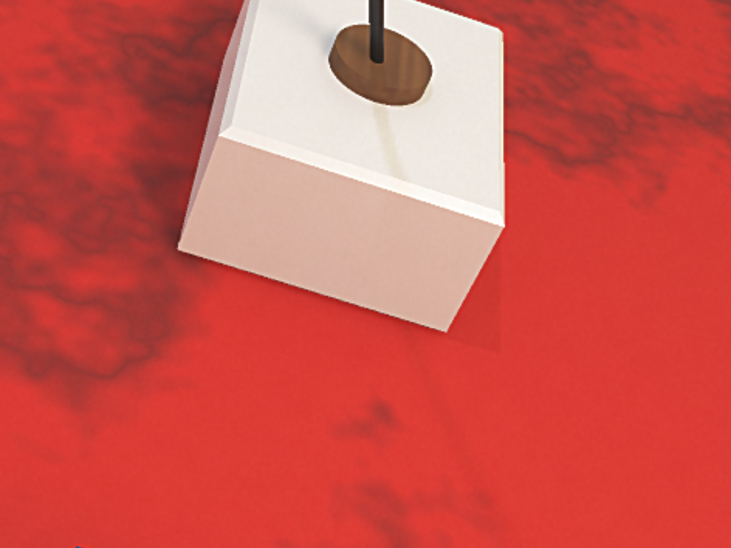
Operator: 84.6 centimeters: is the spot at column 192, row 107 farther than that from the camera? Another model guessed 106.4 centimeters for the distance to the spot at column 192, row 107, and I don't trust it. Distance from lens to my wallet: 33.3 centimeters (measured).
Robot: no
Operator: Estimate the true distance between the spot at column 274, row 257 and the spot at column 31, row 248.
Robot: about 5.4 centimeters
